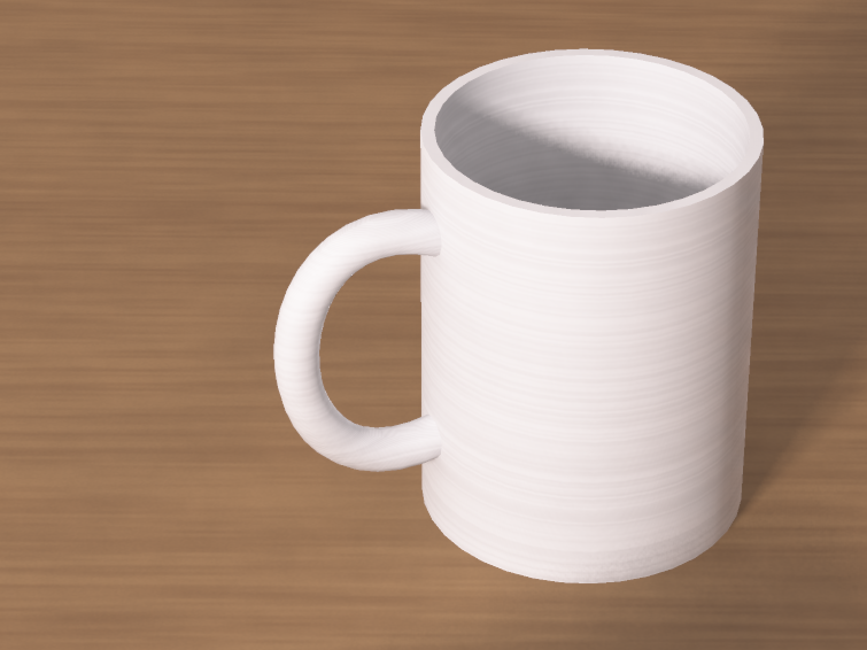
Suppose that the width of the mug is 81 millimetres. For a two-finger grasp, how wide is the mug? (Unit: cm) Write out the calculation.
Real size = 8.1 cm (as stated)
Answer: 8.1 cm
